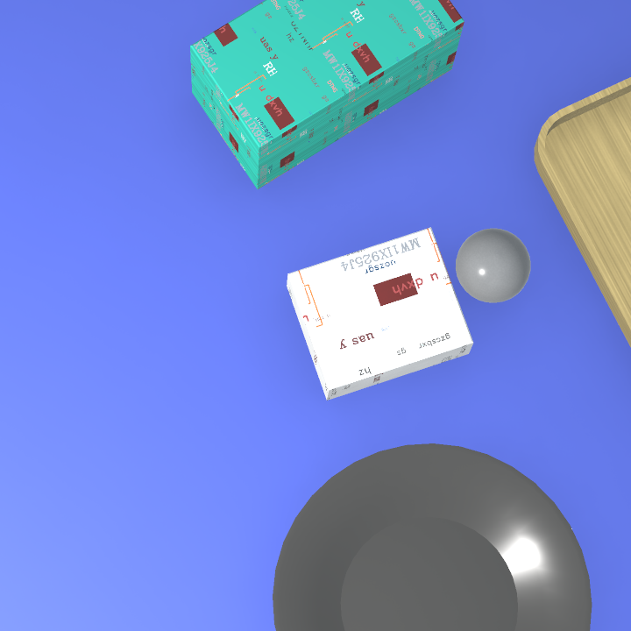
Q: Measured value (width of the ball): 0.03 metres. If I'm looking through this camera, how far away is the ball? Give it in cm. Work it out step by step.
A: Real span = 3.0 cm (your figure)
Edge pixels: (467, 291), (519, 239)
Span in pixels = √((519 - 467)² + (291 - 239)²) = 74 px
Focal length ≈ 2510 px
Depth = focal length × real span / span in pixels = 2510 × 3.0 / 74 = 101.8 cm
